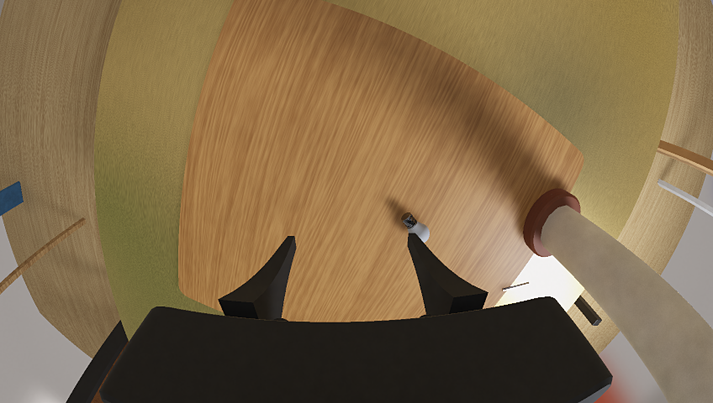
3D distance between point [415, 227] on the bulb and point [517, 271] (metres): 0.185
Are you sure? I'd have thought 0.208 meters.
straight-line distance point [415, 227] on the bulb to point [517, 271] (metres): 0.185
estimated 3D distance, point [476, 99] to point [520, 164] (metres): 0.09
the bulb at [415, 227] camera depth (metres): 0.252
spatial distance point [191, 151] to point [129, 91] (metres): 0.118
